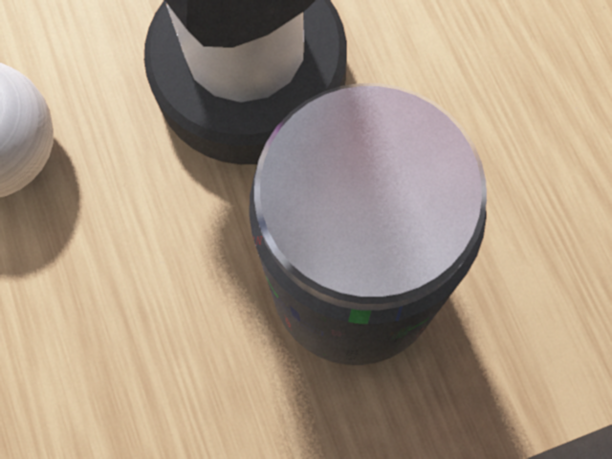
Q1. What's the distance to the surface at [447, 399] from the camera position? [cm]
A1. 39.7 centimetres

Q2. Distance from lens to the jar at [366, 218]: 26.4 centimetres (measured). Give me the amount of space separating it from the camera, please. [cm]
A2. 26.4 centimetres

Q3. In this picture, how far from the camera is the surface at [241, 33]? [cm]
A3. 30.6 centimetres

